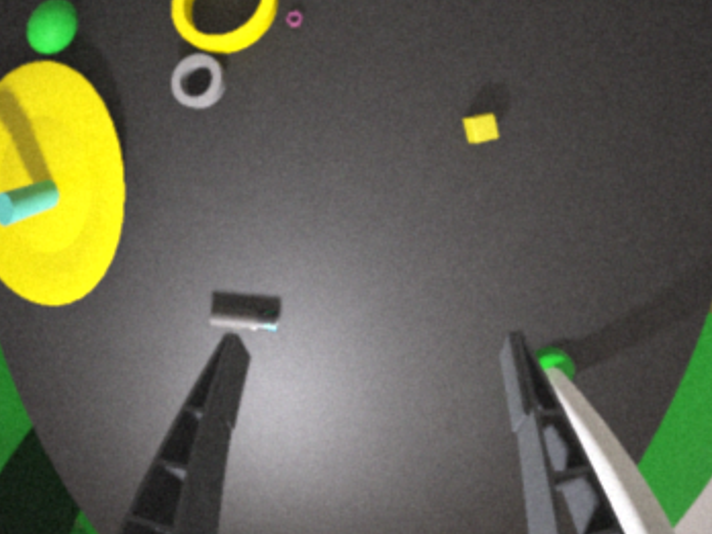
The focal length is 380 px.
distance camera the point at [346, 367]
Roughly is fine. approx. 43 centimeters
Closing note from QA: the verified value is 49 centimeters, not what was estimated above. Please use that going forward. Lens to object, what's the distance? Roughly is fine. 49 centimeters
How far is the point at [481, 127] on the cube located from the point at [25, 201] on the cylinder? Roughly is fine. approx. 51 centimeters
